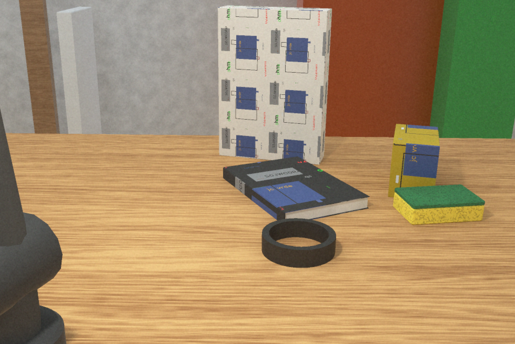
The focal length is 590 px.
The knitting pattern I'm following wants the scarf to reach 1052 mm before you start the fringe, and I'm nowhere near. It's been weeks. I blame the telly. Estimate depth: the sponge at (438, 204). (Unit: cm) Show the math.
True size ~ 12.6 cm
Edge pixels: (393, 206), (484, 202)
Size in the image = sqrt((484 - 393)**2 + (206 - 202)**2) = 91 px
Depth = focal length * true size / size in the image = 590 * 12.6 / 91 = 81.7 cm
